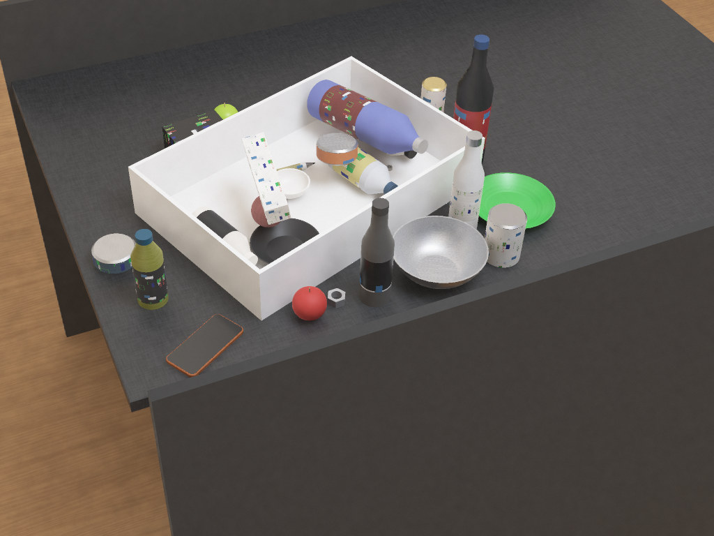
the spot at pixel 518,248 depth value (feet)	6.7
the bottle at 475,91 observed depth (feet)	7
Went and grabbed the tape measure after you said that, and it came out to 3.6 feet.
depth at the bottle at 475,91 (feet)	3.6
